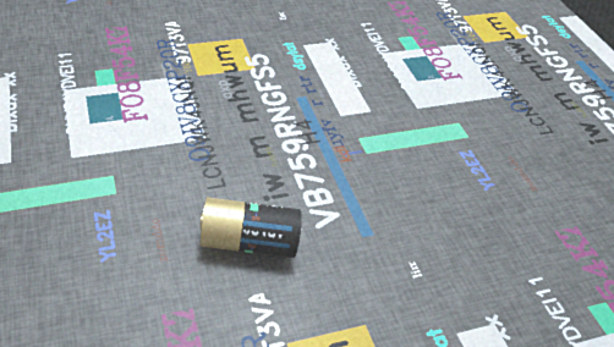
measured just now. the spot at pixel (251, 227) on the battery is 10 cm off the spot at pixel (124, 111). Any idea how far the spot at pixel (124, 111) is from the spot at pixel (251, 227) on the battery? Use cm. 10
